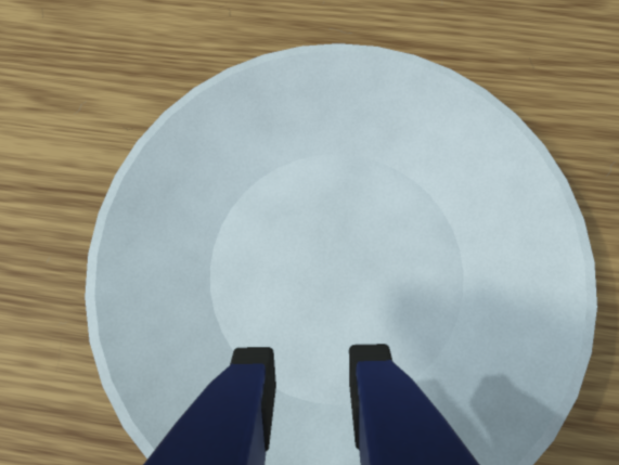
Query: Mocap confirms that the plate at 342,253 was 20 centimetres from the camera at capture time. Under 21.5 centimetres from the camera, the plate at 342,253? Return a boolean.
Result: True
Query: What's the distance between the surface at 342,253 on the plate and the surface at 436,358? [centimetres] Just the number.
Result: 5.6
